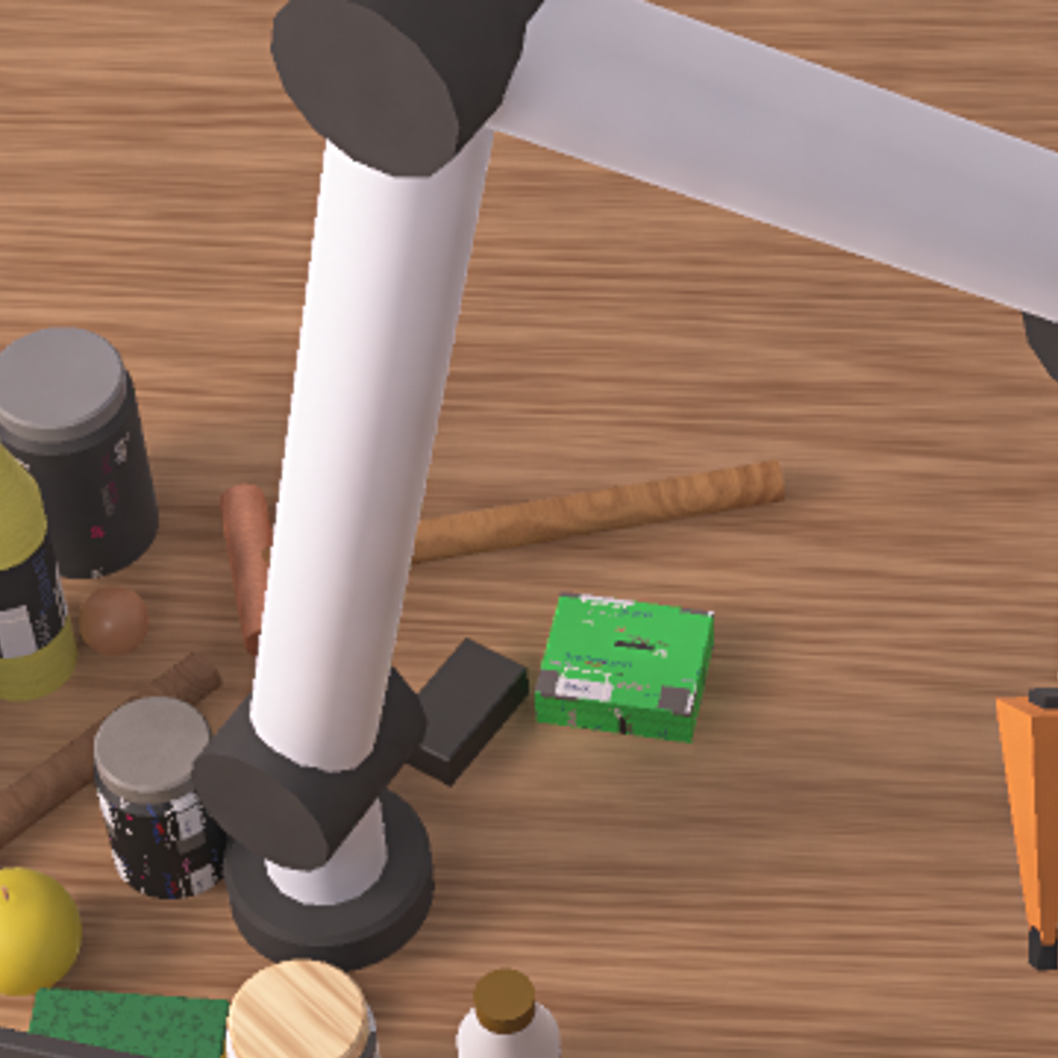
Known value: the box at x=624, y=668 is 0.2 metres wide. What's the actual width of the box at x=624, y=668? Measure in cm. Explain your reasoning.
True span = 20.0 cm (as stated)
Answer: 20.0 cm
